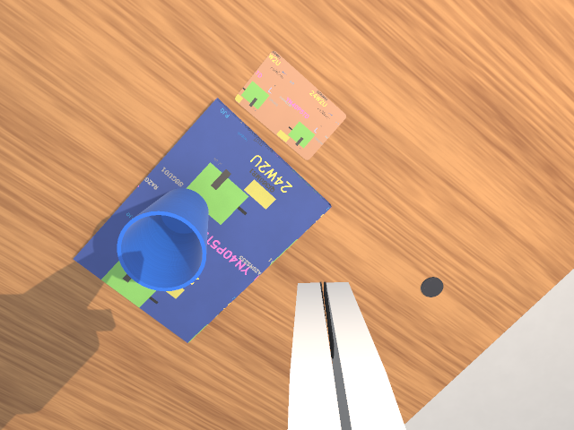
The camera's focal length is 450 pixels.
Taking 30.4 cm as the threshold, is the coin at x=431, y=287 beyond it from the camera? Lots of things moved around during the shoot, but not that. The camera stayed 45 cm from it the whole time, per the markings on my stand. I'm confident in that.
Yep
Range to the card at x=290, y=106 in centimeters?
38.5 cm
